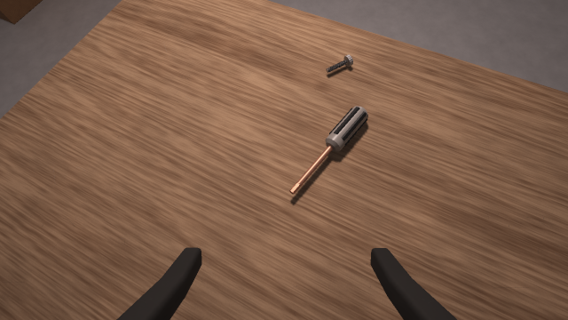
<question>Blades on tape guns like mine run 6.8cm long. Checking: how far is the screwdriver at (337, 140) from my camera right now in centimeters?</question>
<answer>27.9cm.</answer>
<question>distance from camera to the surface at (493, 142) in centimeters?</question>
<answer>28.8cm.</answer>
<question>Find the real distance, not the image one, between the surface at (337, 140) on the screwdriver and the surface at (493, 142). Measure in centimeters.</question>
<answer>14.8cm.</answer>
